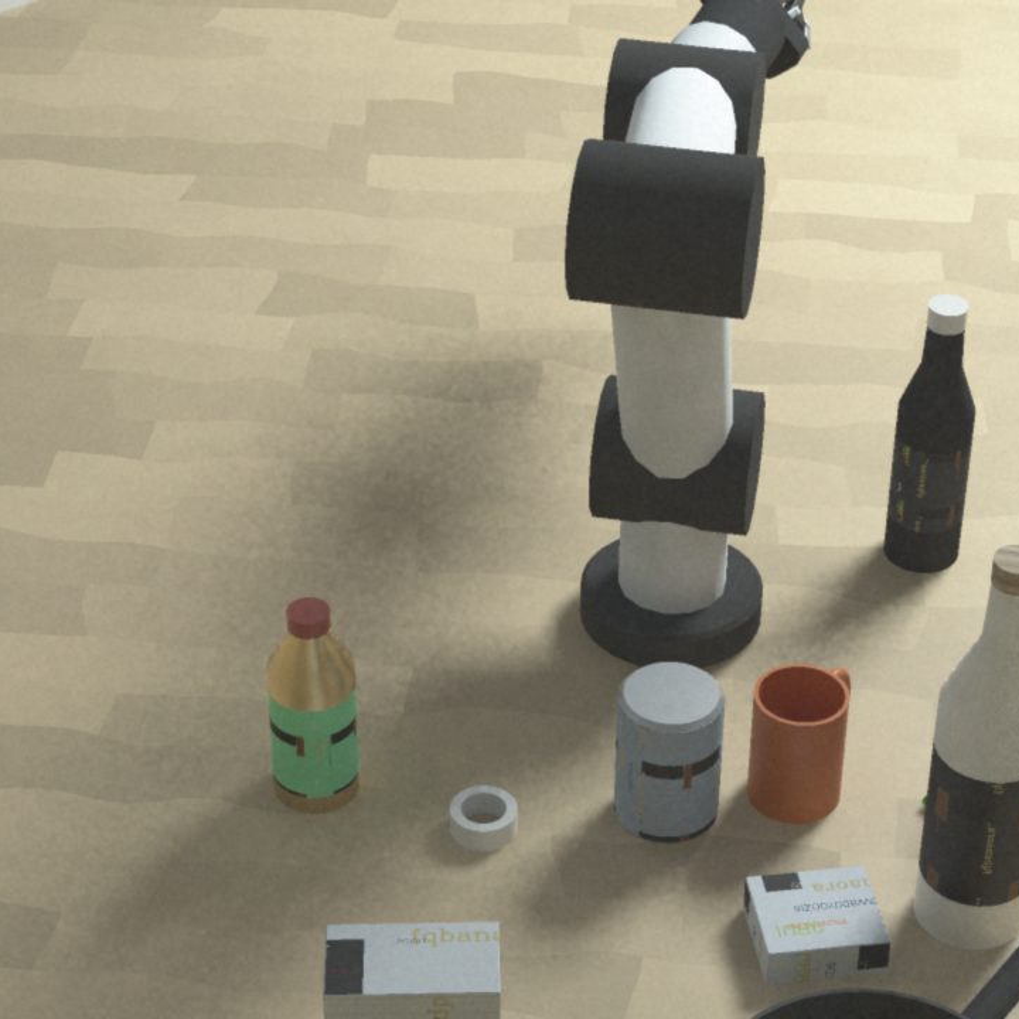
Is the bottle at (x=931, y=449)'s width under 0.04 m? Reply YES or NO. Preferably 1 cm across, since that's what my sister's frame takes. NO
